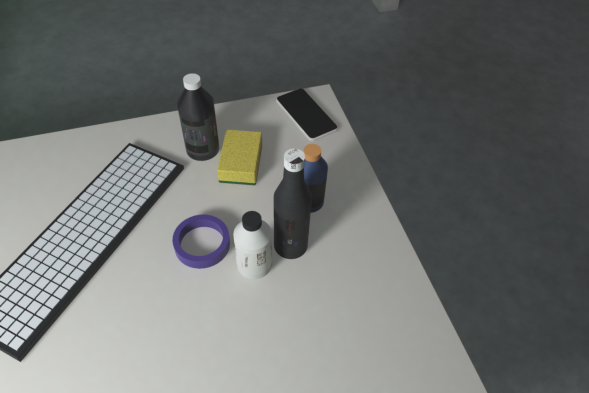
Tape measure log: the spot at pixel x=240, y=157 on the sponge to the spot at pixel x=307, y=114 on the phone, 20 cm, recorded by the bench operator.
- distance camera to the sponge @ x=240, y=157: 98 cm
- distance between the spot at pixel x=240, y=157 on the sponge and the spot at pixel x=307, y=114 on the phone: 20 cm
